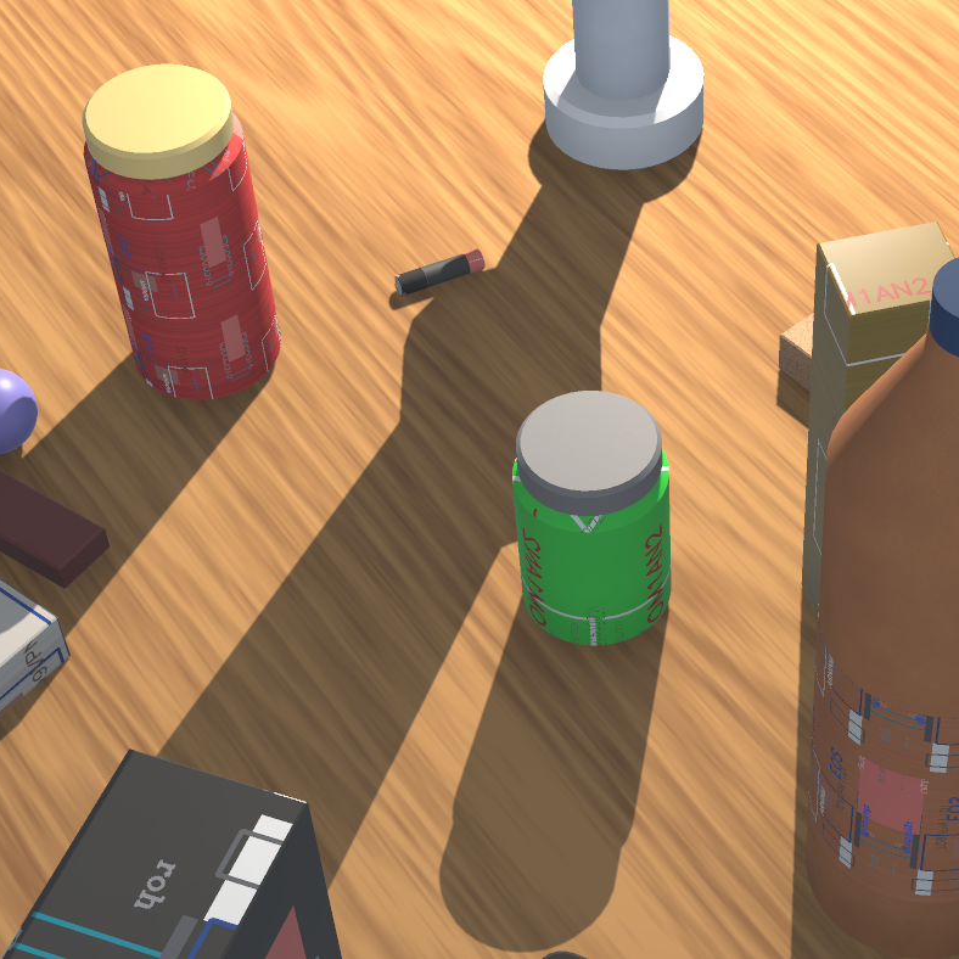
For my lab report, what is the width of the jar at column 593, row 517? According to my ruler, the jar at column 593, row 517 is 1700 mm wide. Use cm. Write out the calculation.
1700 mm can't be right, so I'll go by the picture.
Distance ~ 97.9 cm
Edges: (516, 519), (668, 516)
Span in pixels = sqrt((668 - 516)**2 + (519 - 516)**2) = 152 px
Focal length ~ 2400 px
Real span = distance * span in pixels / focal length = 97.9 * 152 / 2400 = 6.2 cm
